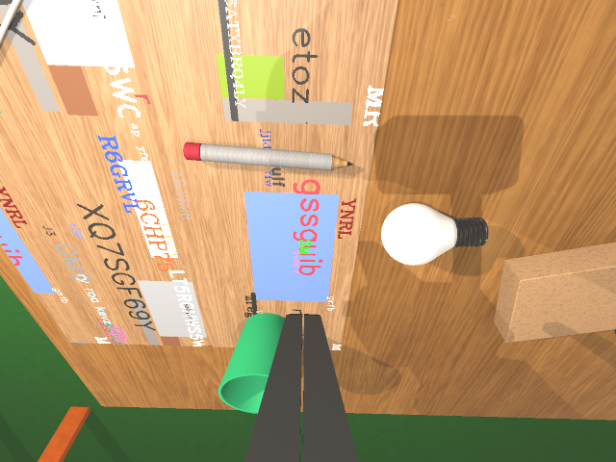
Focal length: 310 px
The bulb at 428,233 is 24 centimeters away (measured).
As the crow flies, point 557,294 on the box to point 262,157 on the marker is 31.5 centimeters.
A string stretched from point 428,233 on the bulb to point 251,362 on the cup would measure 21.2 centimeters.
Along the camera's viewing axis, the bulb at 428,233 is 24 centimeters out.
